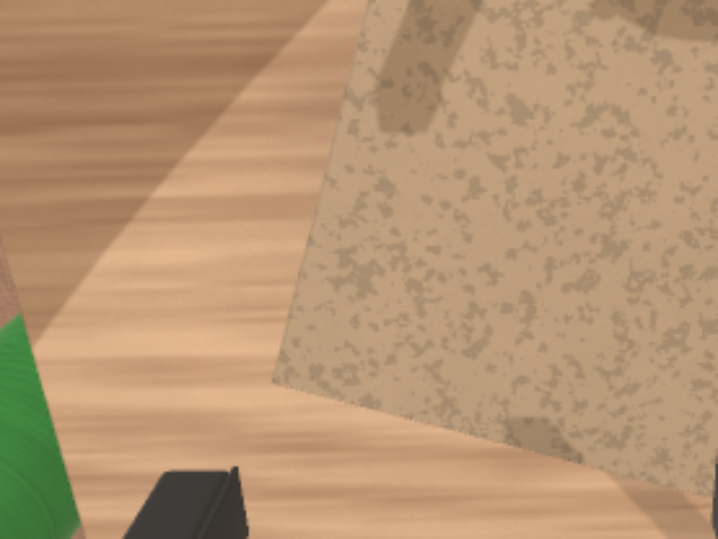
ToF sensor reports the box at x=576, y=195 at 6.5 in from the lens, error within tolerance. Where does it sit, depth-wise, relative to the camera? 6.5 in.
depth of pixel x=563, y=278 Approximately 6.9 in.
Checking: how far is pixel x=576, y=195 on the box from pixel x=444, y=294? Approximately 1.5 in.
